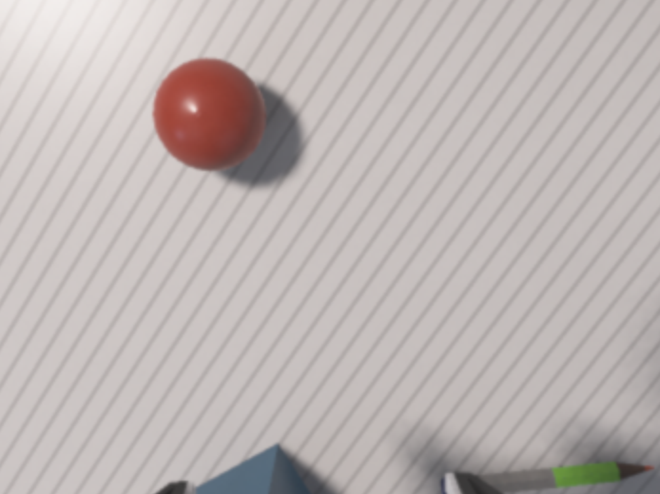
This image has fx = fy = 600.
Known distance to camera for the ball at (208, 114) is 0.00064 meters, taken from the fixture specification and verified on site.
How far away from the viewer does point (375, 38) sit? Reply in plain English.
0.229 meters from the camera.
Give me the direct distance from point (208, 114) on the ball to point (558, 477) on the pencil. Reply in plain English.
That's roughly 0.2 meters.
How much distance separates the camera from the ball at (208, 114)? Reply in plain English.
That 0.00064 meters doesn't fit this picture. I'd estimate 0.196 meters.
